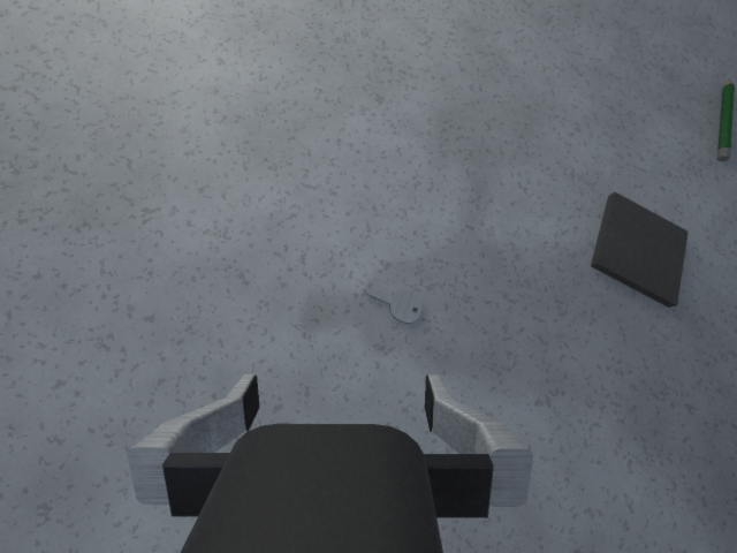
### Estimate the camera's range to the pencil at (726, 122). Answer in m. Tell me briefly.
Depth: 0.401 meters.

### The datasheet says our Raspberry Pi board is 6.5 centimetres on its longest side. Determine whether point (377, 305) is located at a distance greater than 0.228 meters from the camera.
Yep

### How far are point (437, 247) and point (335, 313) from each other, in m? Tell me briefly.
Looks like 0.098 meters.

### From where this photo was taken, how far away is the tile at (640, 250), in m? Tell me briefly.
The tile at (640, 250) sits about 0.328 meters away.

